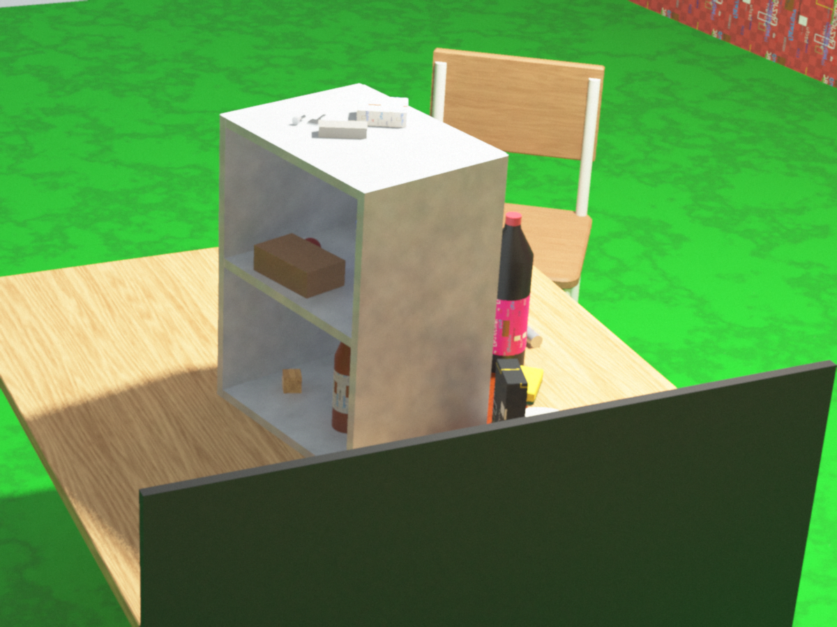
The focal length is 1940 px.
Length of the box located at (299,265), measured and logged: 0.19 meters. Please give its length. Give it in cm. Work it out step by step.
Actual span ≈ 19.0 cm (your figure)
No estimate is needed, so the answer is 19.0 cm.
